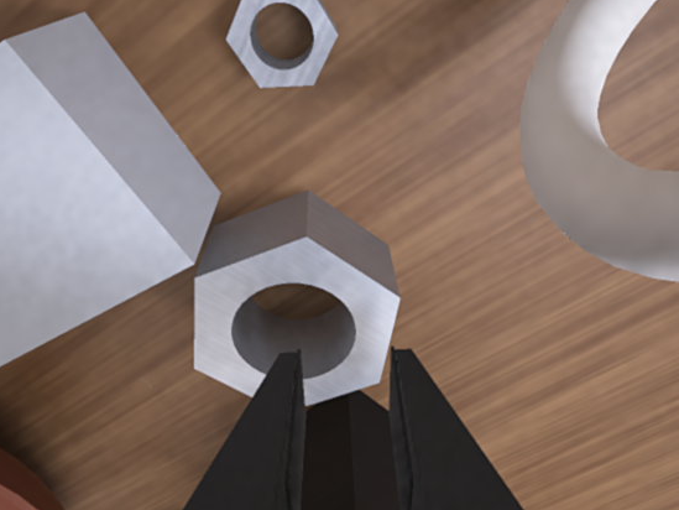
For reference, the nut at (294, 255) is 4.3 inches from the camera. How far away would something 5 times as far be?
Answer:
That would be 21.5 inches.
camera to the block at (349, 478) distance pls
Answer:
The distance between the lens and the block at (349, 478) is 5.2 inches.
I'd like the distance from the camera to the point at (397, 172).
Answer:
The distance from the camera to the point at (397, 172) is 4.9 inches.
